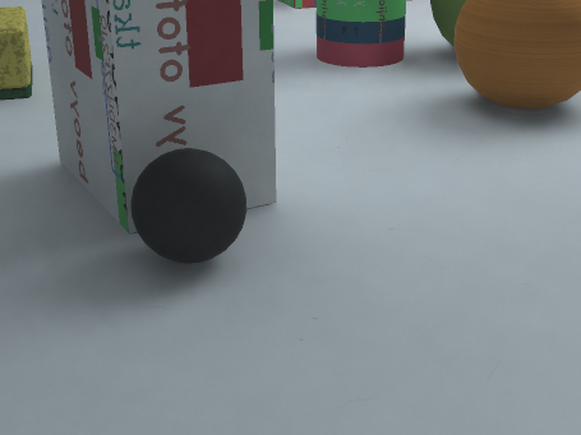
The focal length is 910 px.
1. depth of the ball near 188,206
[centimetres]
29.7 cm.
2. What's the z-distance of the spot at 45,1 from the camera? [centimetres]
38.3 cm.
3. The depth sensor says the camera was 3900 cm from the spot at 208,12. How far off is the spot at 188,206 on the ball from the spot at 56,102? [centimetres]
13.2 cm.
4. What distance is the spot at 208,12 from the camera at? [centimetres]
It looks closer to 32.6 cm, so I'd double-check that 3900 cm.
